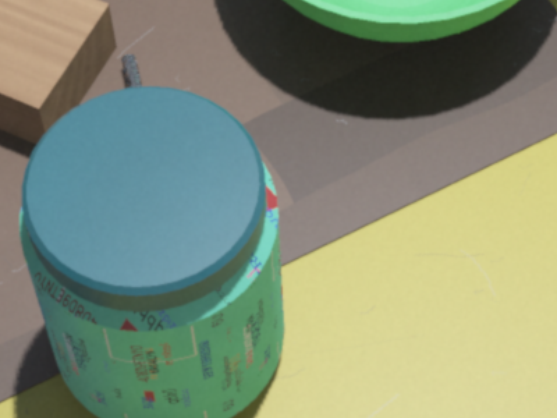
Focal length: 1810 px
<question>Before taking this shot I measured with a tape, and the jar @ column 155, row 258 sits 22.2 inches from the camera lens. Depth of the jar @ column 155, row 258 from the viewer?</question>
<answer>22.2 inches</answer>
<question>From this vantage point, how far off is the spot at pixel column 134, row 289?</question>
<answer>~22 inches</answer>
